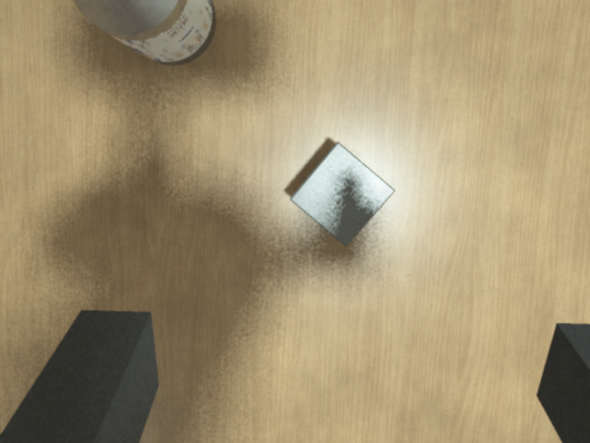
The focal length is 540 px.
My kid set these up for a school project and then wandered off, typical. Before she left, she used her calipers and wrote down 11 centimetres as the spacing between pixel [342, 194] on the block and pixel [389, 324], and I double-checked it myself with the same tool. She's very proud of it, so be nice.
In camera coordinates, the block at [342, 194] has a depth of 32 centimetres.
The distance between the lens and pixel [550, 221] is 36 centimetres.
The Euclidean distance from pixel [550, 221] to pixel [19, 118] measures 37 centimetres.
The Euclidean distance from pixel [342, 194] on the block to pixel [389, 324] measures 11 centimetres.
